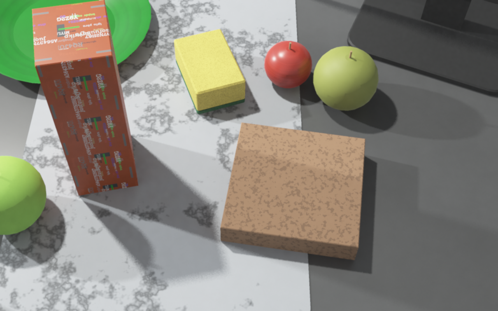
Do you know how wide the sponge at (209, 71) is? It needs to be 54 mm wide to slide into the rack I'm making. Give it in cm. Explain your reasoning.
Distance from the camera: about 83.9 cm
Opposite edges: (184, 81), (235, 60)
Size in the image = sqrt((235 - 184)^2 + (81 - 60)^2) = 55 px
Focal length: about 680 px
Physical size = distance from the camera * size in the image / focal length = 83.9 * 55 / 680 = 6.8 cm
